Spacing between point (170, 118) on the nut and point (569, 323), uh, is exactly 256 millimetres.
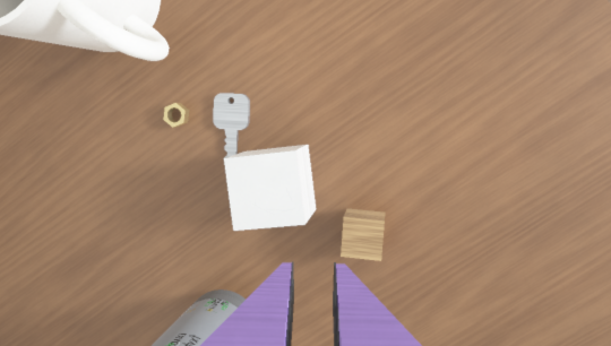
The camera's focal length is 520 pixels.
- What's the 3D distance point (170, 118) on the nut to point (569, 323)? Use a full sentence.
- The Euclidean distance from point (170, 118) on the nut to point (569, 323) measures 256 millimetres.
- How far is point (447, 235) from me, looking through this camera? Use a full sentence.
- Point (447, 235) sits 298 millimetres from the camera.
